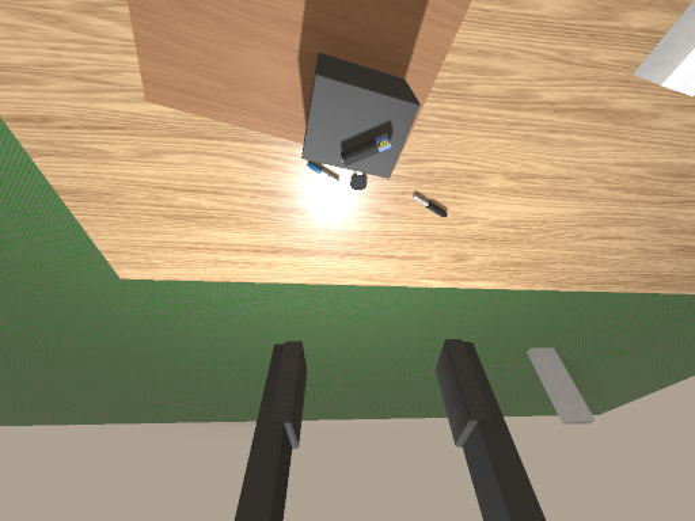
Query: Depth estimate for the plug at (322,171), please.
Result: Approximately 39.6 cm
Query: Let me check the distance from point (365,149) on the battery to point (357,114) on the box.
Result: Approximately 3.2 cm
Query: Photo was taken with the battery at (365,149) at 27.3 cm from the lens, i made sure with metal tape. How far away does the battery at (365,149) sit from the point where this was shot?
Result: 27.3 cm
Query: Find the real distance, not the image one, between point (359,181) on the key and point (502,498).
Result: Approximately 36.7 cm
